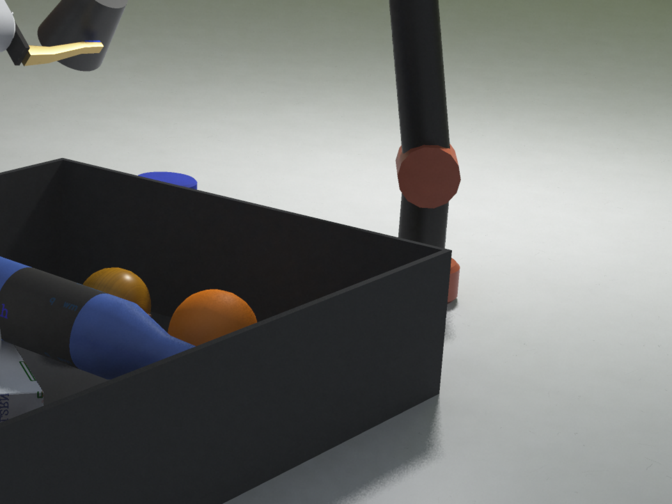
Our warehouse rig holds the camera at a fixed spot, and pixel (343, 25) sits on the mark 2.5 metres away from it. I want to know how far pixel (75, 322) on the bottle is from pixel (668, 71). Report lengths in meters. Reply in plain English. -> I get 1.38 metres.
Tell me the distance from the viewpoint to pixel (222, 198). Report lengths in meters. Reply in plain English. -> The depth is 1.27 metres.
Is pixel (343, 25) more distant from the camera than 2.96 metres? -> No
